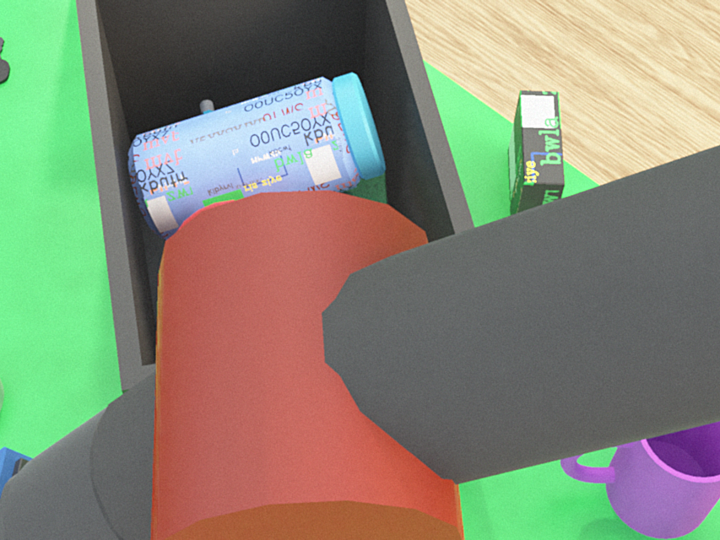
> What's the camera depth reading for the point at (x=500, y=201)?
Approximately 885 mm.
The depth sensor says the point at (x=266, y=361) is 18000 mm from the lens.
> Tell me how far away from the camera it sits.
It looks closer to 364 mm, so I'd double-check that 18000 mm.
